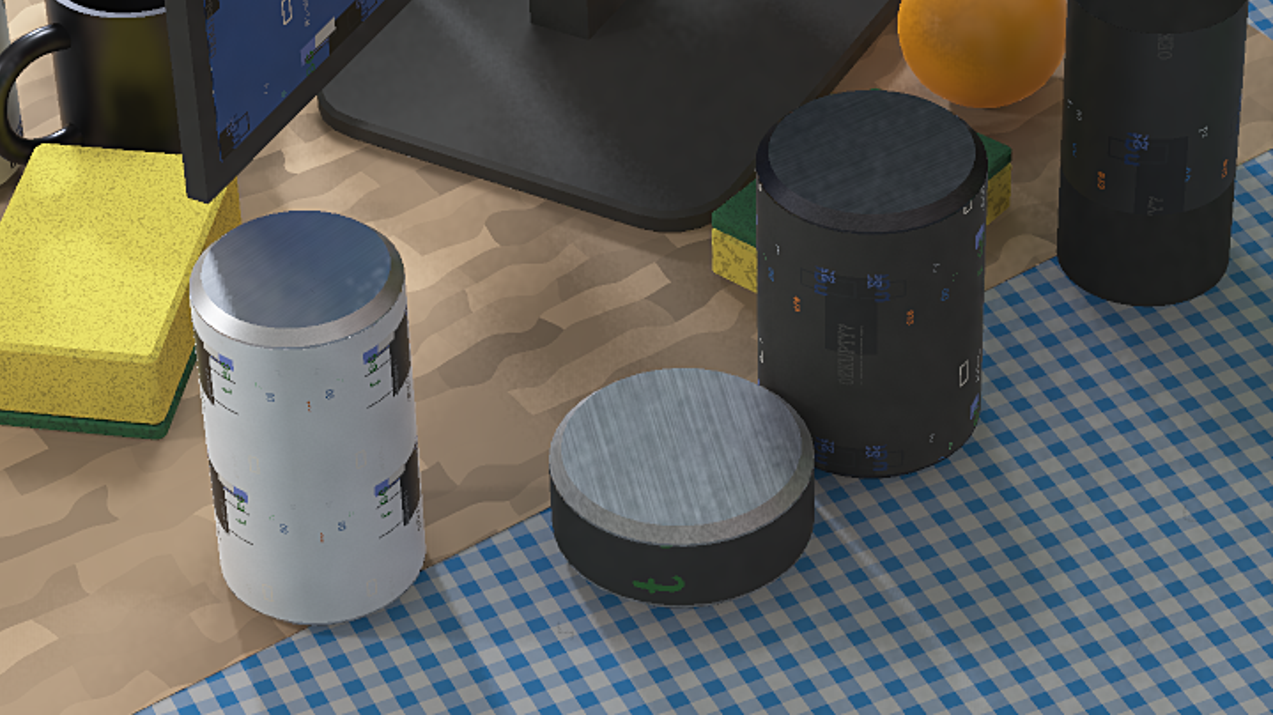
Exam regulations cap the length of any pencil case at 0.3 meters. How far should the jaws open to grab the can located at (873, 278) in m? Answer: 0.07 meters
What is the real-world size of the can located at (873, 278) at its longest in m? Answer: 0.13 meters
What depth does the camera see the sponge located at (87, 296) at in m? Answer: 1.42 meters
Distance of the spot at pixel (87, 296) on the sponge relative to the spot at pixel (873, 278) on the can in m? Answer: 0.27 meters
